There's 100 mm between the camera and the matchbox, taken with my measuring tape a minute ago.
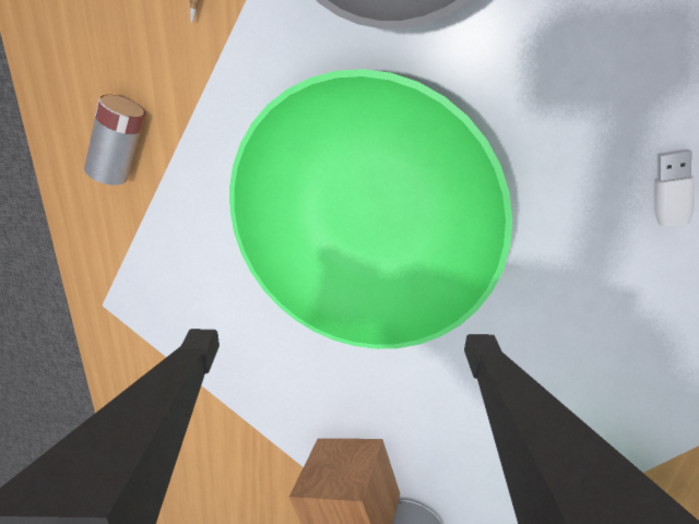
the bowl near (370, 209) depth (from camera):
265 mm
